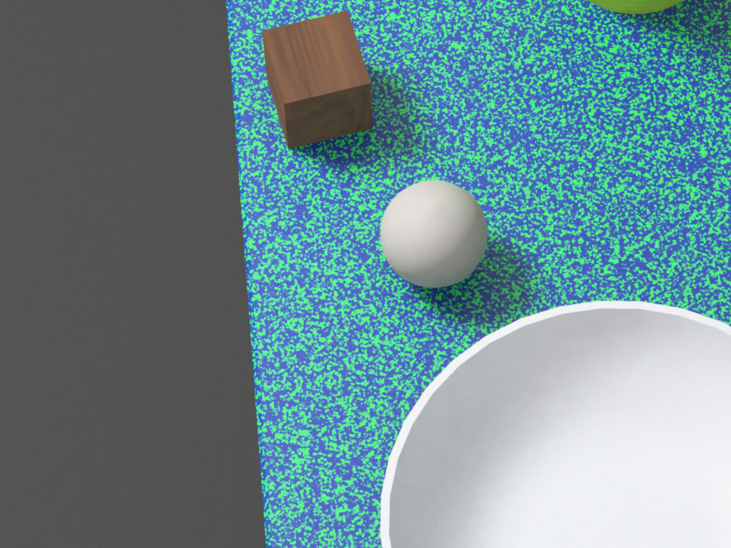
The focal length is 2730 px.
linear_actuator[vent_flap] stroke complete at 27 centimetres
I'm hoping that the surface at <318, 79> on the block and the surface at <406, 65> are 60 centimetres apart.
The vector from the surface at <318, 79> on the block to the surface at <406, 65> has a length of 5 centimetres.
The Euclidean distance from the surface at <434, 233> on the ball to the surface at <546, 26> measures 13 centimetres.
